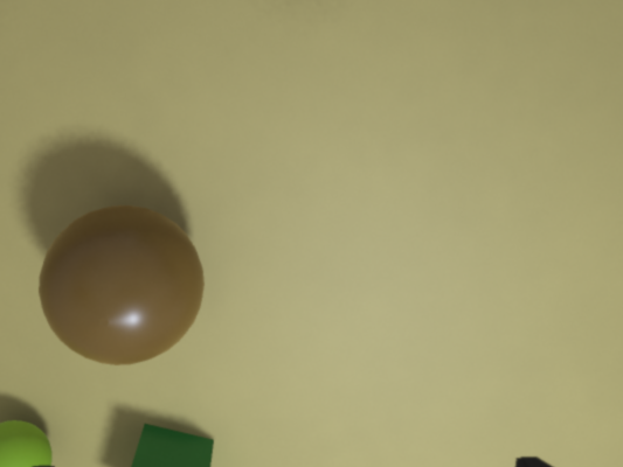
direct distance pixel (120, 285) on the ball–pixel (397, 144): 5 inches
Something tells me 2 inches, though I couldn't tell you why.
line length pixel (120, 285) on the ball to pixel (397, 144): 5 inches
